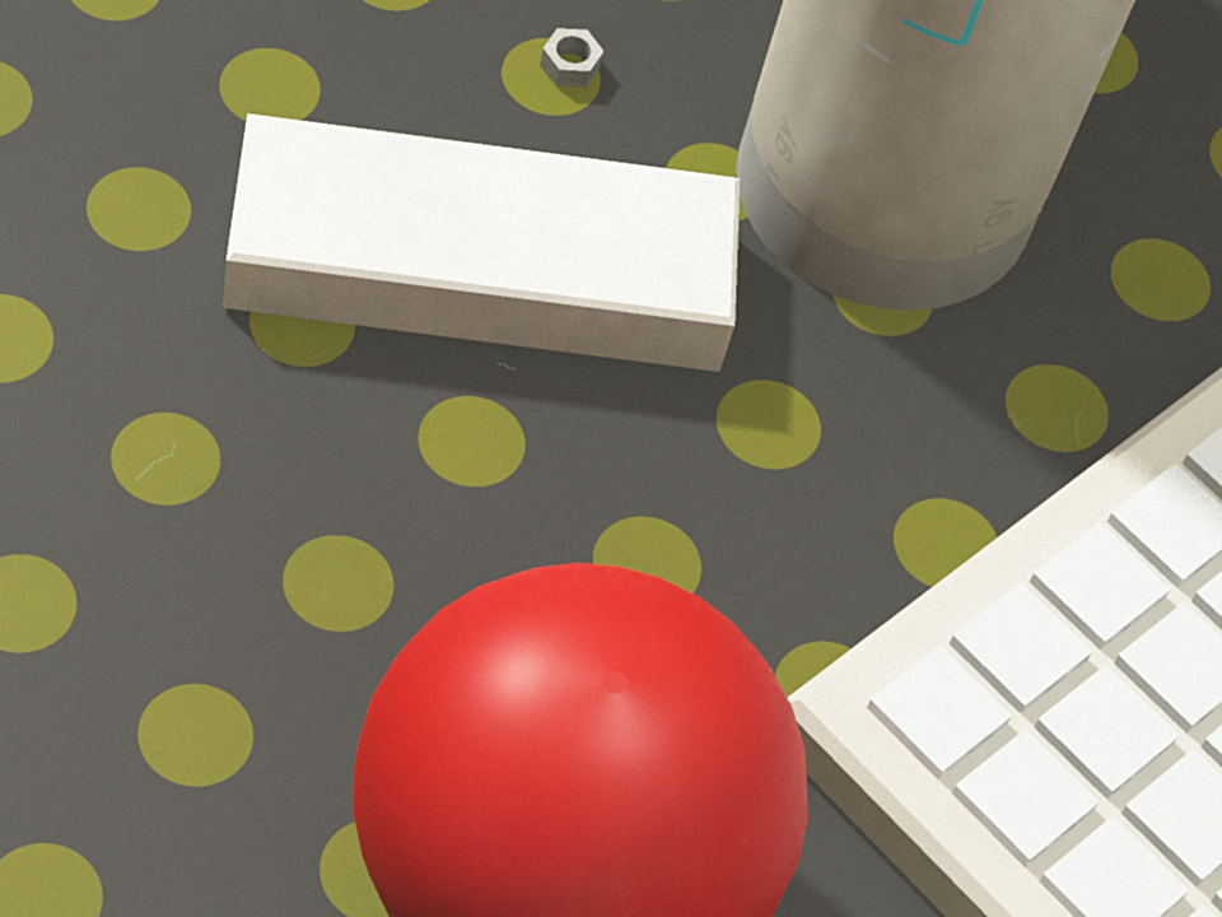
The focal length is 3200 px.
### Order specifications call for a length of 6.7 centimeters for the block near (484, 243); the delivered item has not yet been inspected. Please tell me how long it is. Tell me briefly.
Looks like 8.6 centimeters.

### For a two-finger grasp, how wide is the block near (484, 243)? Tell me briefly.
3.4 centimeters wide.

